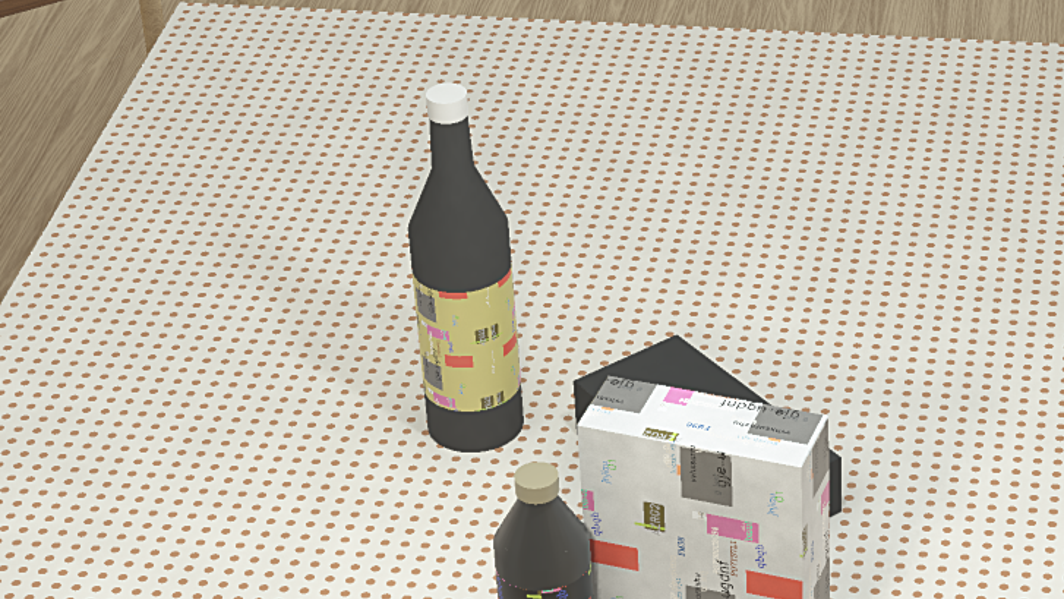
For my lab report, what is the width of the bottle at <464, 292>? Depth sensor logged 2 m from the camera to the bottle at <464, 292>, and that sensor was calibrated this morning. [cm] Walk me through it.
Depth ≈ 200.0 cm (as stated)
Edge pixels: (411, 272), (512, 264)
Span in pixels = √((512 − 411)² + (272 − 264)²) = 101 px
Focal length ≈ 3080 px
Physical span = depth × span in pixels / focal length = 200.0 × 101 / 3080 = 6.6 cm
